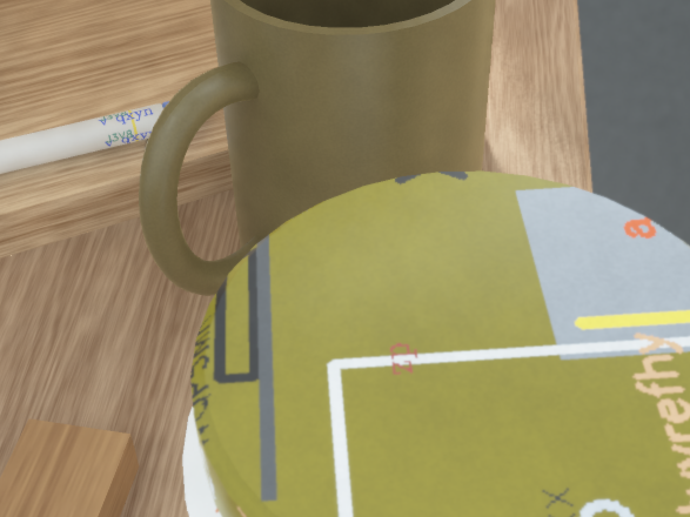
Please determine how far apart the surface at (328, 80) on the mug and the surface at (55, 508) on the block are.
~126 millimeters

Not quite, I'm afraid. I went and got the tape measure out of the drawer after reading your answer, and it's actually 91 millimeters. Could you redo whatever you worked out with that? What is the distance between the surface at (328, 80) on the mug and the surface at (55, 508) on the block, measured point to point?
91 millimeters

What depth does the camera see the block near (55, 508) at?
~202 millimeters

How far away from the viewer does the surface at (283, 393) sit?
~104 millimeters

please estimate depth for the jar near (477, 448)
~99 millimeters

